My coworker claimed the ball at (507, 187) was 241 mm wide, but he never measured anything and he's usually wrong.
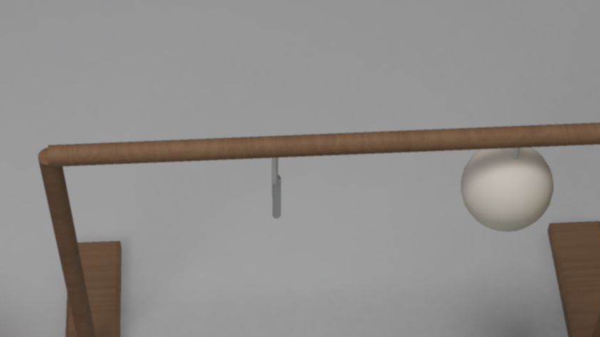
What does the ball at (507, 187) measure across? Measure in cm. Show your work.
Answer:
Distance from the camera ≈ 66.9 cm
Edges: (461, 191), (552, 188)
Apparent size = sqrt((552 - 461)^2 + (191 - 188)^2) = 91 px
Focal length ≈ 1450 px
Real size = distance from the camera * apparent size / focal length = 66.9 * 91 / 1450 = 4.2 cm
